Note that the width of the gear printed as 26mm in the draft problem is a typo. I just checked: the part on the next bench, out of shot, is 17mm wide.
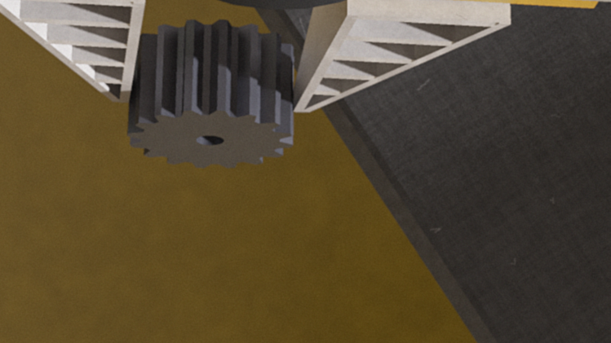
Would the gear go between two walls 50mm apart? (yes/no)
yes
